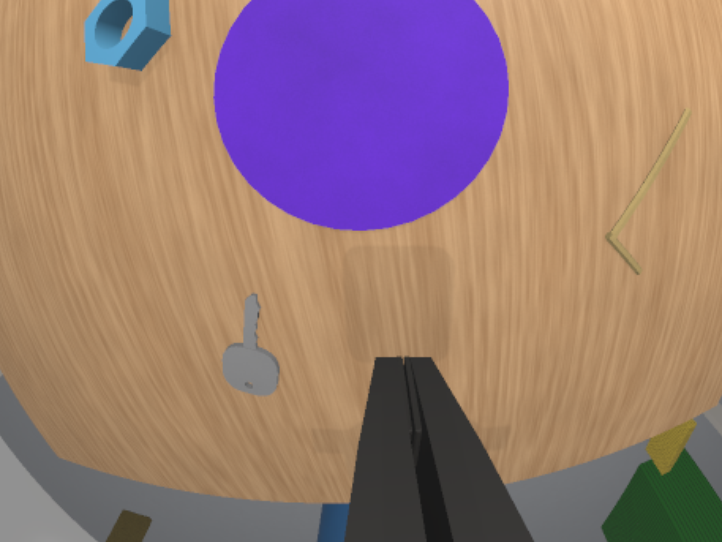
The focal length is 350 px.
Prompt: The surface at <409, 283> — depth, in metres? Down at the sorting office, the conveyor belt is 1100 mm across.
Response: about 0.129 m

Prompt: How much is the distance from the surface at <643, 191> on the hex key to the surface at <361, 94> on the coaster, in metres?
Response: about 0.117 m

